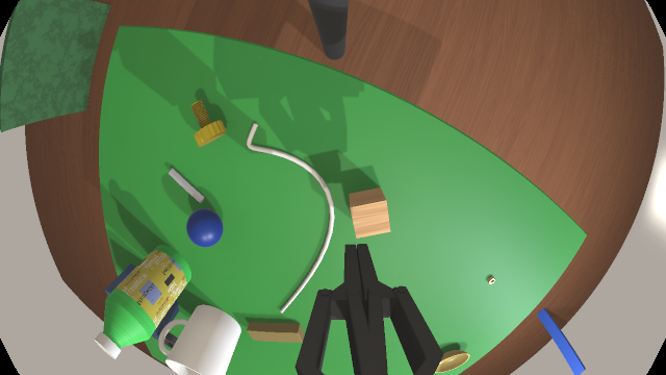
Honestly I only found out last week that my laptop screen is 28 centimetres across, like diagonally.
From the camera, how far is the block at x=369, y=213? approx. 18.1 centimetres
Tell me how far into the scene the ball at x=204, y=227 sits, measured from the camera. approx. 18.8 centimetres
